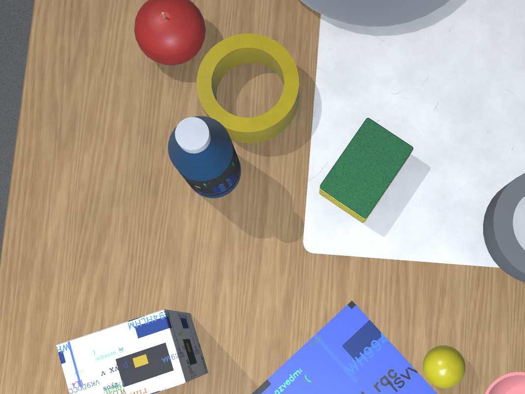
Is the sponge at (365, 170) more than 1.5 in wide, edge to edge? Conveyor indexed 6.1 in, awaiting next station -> yep
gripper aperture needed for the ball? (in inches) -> I'd estimate 1.6 in.
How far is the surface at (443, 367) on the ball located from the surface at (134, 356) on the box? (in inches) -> I'd say 12 in.
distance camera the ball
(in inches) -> It's 30.7 in away.
